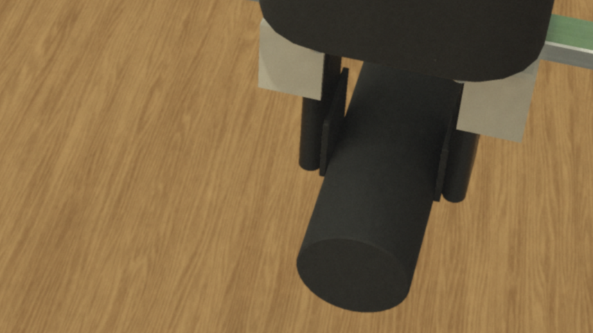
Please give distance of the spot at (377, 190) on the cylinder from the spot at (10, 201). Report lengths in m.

1.898 m

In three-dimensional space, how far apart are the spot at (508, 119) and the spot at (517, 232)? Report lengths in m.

1.783 m

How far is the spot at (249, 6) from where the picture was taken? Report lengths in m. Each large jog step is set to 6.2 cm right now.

2.679 m

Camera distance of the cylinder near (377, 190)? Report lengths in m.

0.365 m

